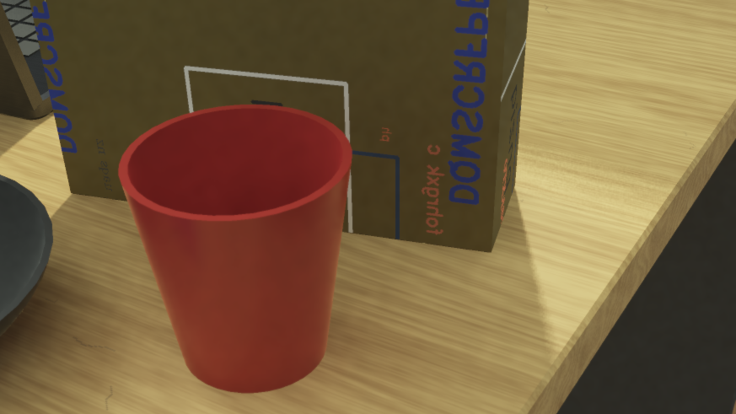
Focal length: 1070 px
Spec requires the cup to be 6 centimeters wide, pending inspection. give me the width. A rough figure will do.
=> 7 centimeters
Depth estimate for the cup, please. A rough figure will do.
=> 34 centimeters
